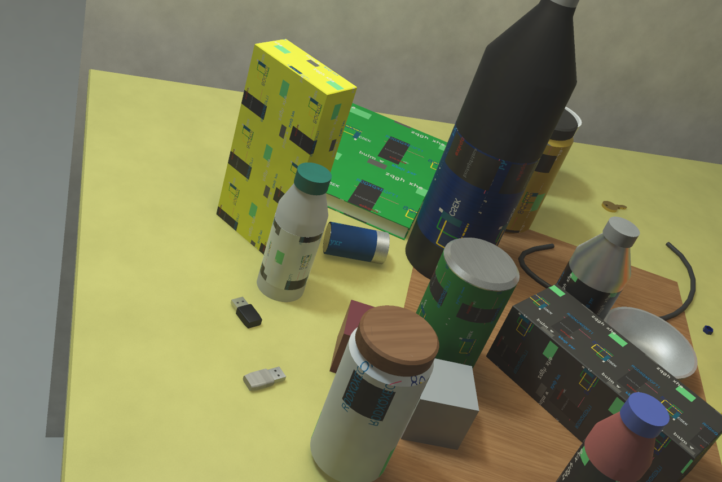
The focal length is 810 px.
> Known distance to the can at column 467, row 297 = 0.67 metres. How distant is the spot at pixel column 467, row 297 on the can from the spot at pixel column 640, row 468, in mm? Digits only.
184
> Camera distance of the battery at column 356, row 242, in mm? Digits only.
830
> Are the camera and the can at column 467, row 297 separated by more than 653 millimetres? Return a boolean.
true
